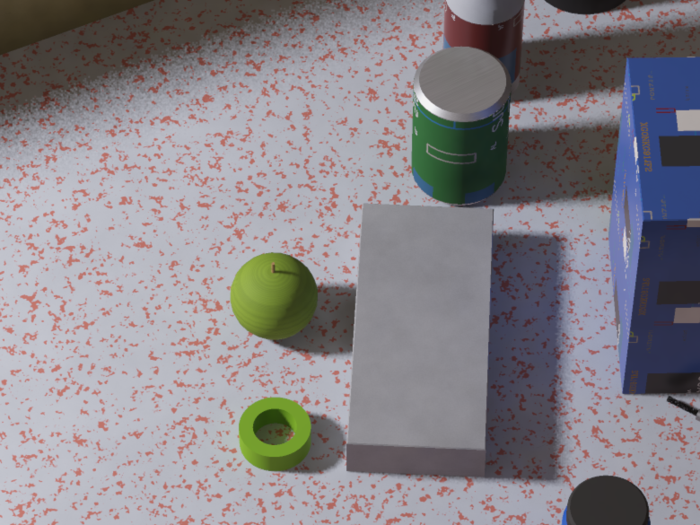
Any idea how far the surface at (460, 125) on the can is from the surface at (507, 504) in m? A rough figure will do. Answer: 0.3 m.
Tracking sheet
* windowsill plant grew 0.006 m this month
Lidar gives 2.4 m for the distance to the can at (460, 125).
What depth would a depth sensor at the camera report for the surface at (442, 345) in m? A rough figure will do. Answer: 2.4 m.
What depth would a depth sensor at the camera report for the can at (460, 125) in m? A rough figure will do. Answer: 2.4 m.
